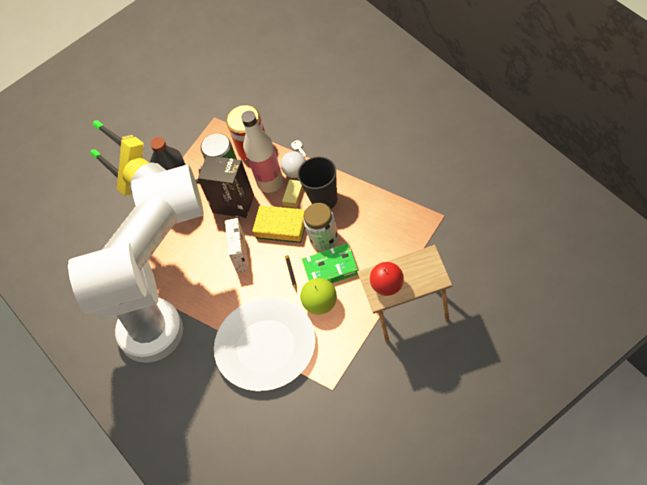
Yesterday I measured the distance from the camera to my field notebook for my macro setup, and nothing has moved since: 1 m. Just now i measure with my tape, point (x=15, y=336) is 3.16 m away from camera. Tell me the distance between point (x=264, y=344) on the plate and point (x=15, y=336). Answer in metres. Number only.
1.16
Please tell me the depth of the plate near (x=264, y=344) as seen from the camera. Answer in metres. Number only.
2.28
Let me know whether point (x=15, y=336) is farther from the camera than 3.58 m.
No
